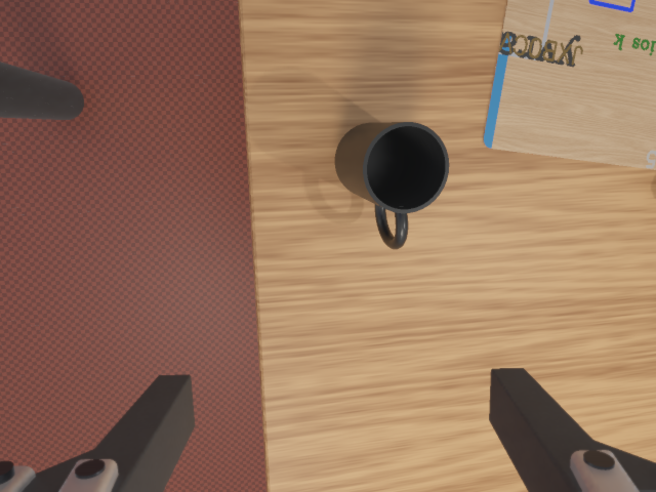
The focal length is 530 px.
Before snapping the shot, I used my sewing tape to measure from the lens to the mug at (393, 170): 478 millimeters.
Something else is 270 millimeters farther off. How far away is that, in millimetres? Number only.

748

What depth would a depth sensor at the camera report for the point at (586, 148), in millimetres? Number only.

515

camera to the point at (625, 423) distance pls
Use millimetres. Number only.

604

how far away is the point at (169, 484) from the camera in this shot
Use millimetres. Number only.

1524

